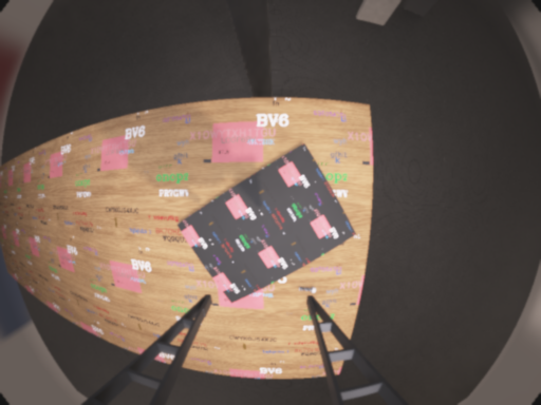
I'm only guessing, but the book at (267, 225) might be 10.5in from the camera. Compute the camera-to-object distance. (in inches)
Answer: 11
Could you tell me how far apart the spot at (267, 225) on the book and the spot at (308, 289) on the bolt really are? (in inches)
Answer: 4.8
